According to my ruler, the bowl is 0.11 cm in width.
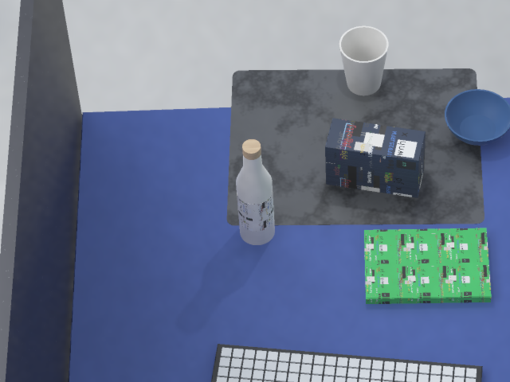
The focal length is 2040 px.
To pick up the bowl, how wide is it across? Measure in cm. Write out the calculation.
0.11 cm can't be right, so I'll go by the picture.
Depth ≈ 361.3 cm
Edge pixels: (457, 95), (500, 138)
Apparent size = √((500 - 457)² + (138 - 95)²) = 61 px
Actual size = depth × apparent size / focal length = 361.3 × 61 / 2040 = 10.8 cm
